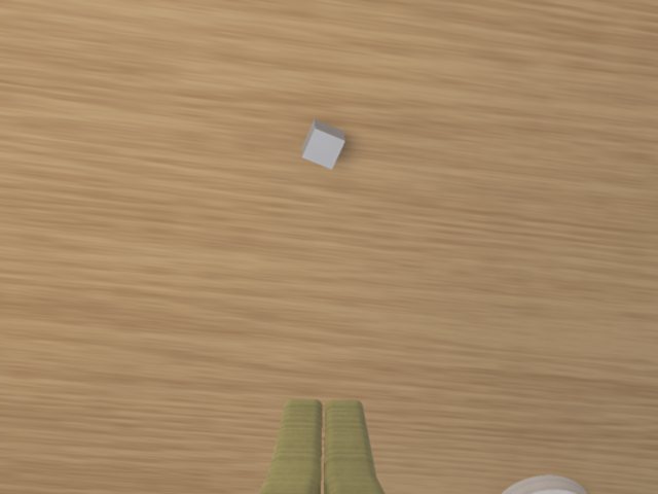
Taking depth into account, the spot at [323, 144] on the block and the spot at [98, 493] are 372mm apart.
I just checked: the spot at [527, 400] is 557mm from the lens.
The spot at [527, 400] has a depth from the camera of 557mm.
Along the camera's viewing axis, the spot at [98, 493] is 585mm out.
